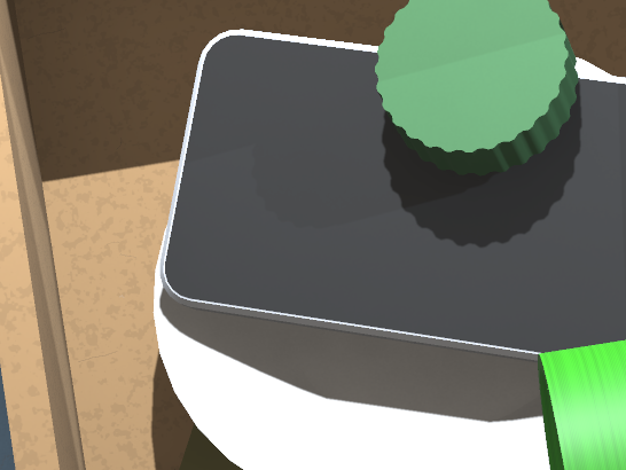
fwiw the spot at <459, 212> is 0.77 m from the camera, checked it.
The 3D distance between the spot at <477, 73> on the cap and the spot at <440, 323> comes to 0.06 m.
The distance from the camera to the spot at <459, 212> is 0.77 m.
